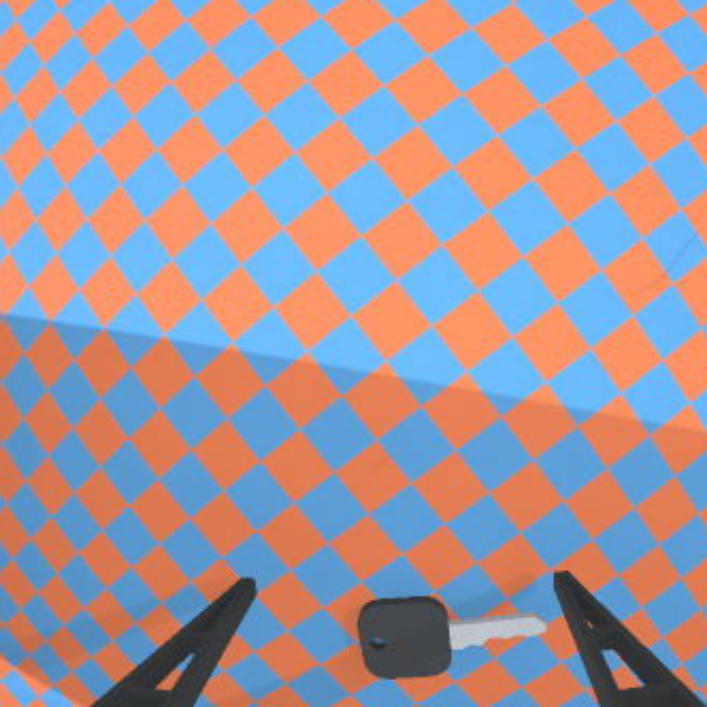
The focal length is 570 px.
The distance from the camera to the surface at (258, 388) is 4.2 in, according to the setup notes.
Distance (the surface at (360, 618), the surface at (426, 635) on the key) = 0.5 in
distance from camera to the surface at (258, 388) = 4.2 in
